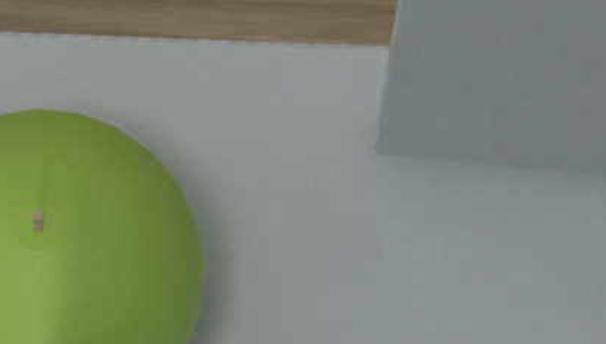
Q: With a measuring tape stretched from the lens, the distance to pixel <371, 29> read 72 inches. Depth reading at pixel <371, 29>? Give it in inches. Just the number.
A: 72
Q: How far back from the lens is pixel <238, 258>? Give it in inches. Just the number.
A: 44.9
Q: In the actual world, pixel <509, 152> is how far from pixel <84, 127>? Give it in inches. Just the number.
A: 4.9
